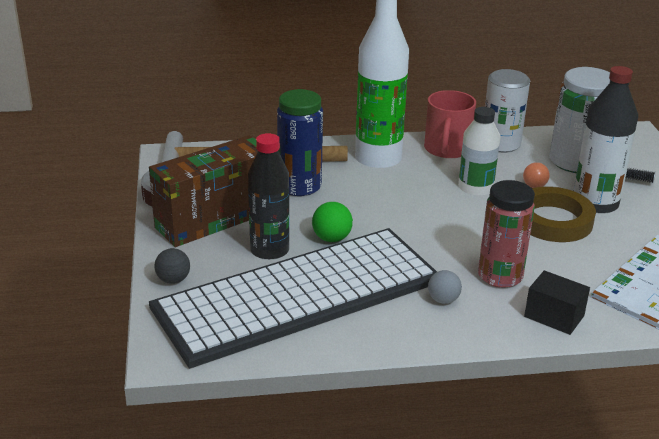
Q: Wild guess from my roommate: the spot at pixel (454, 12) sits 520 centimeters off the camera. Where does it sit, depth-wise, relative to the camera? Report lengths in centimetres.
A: 398.6 centimeters or so.
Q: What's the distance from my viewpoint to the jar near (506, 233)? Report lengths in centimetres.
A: About 121.7 centimeters from the camera.
